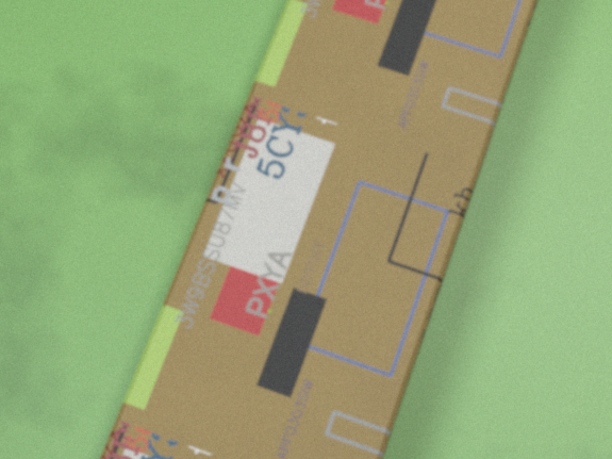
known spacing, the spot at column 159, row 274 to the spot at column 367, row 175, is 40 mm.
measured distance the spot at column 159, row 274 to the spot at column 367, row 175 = 40 mm
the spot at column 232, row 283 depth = 198 mm
